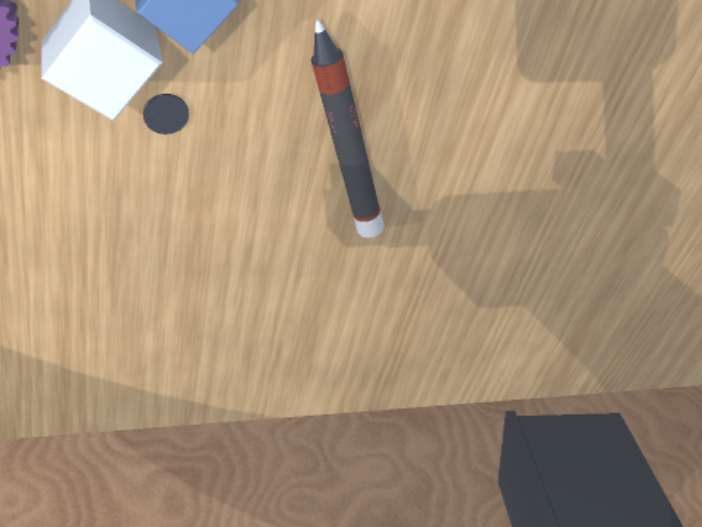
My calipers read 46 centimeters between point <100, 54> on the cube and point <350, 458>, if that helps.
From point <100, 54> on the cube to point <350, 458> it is 46 centimeters.
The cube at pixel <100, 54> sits 31.1 centimeters from the camera.
